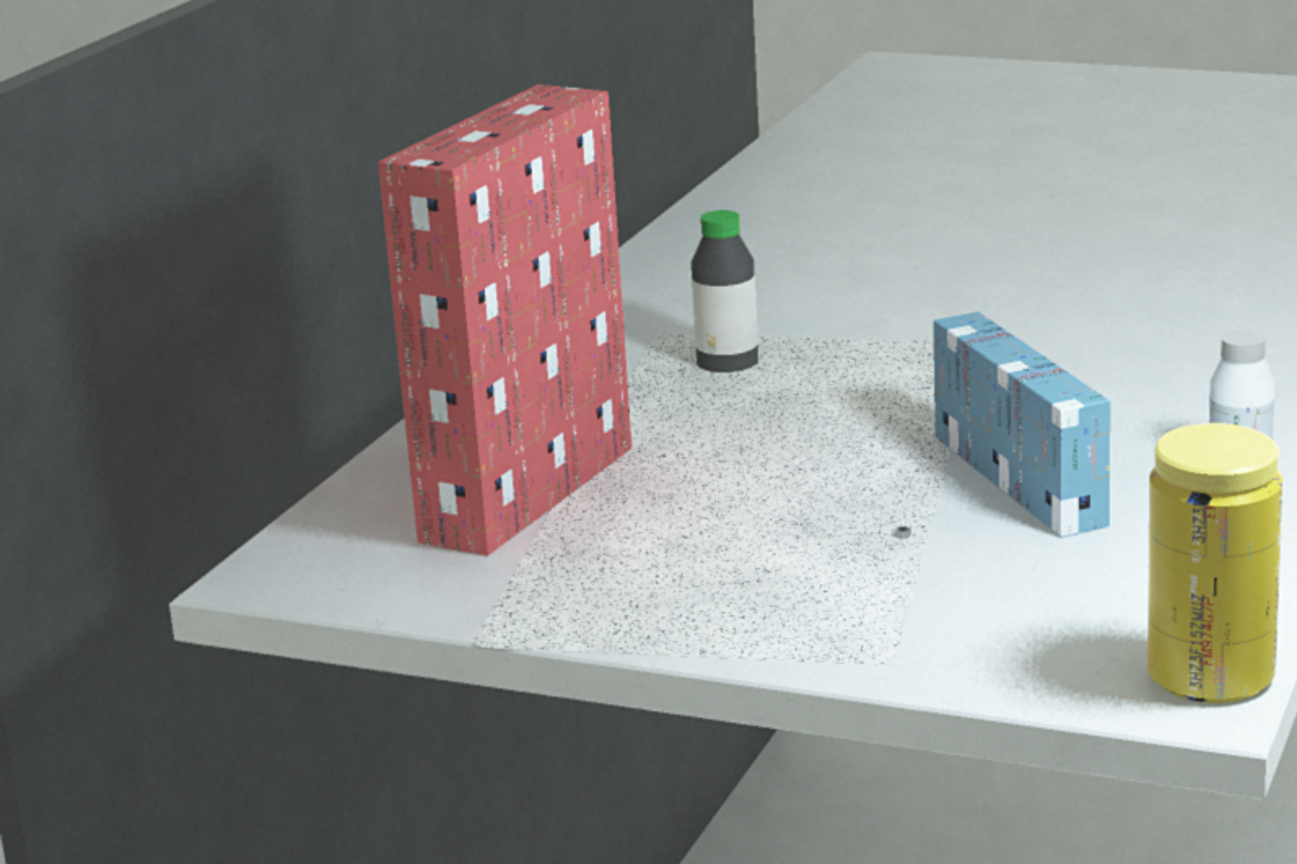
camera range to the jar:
147 centimetres.
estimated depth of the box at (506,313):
171 centimetres.
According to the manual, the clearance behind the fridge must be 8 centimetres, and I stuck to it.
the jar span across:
7 centimetres.
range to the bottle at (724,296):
200 centimetres.
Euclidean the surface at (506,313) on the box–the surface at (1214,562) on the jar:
51 centimetres.
